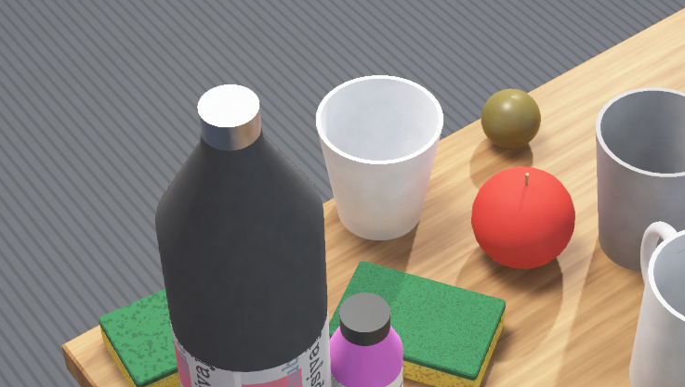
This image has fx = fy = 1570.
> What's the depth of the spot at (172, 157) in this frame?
Relative to the camera, the spot at (172, 157) sits at a depth of 219.8 centimetres.
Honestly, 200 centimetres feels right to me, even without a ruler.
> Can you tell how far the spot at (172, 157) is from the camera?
The distance from the camera to the spot at (172, 157) is 219.8 centimetres.
